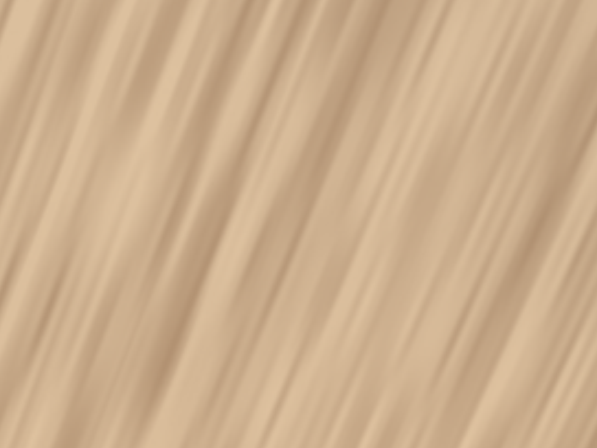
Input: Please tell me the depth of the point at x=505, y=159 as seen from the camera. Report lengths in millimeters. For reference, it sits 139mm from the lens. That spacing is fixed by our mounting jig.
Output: 139mm
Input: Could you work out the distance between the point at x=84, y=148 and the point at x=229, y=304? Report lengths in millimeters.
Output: approx. 21mm
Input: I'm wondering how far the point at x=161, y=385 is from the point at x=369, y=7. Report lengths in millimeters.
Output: approx. 43mm
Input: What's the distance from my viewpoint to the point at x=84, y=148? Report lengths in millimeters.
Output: approx. 142mm
